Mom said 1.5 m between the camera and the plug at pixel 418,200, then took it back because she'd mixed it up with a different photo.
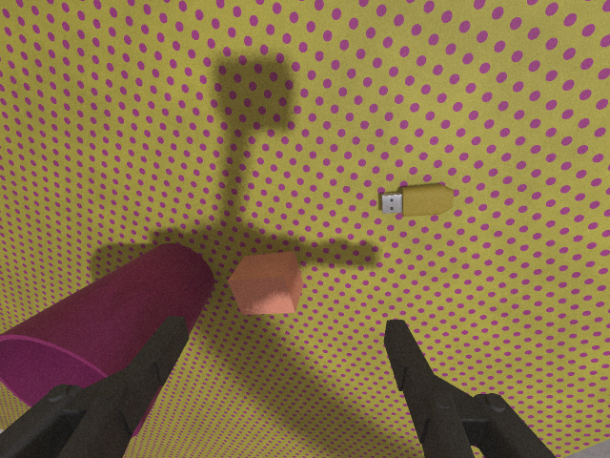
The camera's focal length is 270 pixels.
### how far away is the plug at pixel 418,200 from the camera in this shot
0.162 m

